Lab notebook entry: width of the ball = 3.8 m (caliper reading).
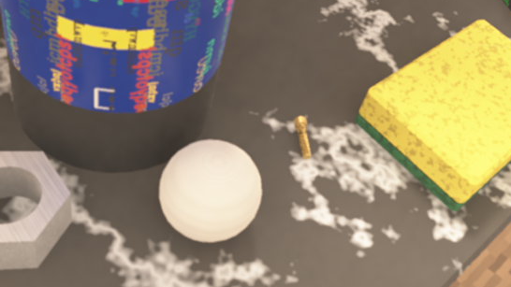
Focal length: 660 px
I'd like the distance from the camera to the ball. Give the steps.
3.8 m can't be right, so I'll go by the picture.
True span ≈ 3.8 cm
Edge pixels: (159, 191), (260, 191)
Span in pixels = 260 − 159 = 101 px
Distance = focal length × true span ÷ span in pixels = 660 × 3.8 ÷ 101 = 24.8 cm
